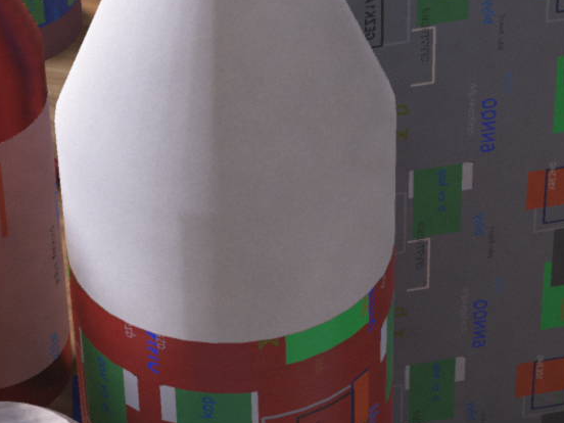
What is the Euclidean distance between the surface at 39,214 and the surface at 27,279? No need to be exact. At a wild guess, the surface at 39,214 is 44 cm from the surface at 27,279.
2 cm

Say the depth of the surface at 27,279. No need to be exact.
69 cm

